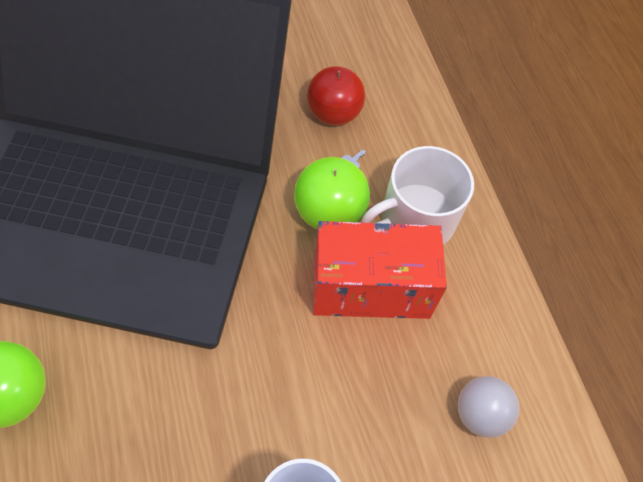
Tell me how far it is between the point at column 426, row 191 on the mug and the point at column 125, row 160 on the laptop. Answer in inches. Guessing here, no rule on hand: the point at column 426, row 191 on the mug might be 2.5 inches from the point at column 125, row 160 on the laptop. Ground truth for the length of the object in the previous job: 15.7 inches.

about 13.5 inches

